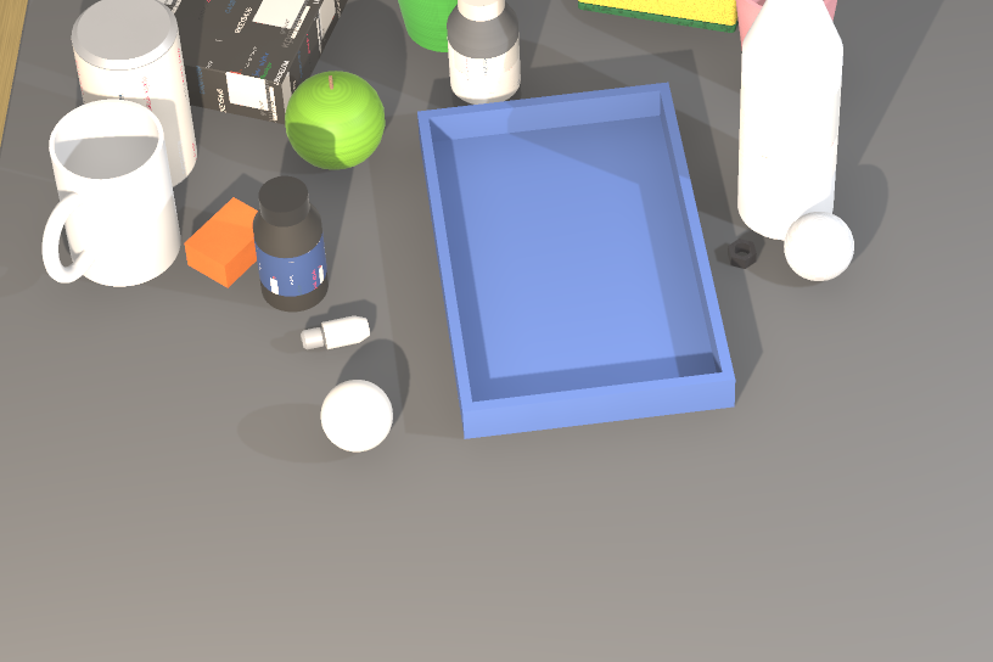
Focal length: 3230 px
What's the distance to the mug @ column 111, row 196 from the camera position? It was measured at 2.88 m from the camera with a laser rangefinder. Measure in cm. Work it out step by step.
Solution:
Distance from the camera: about 288.0 cm (given)
No estimate is needed, so the answer is 288.0 cm.
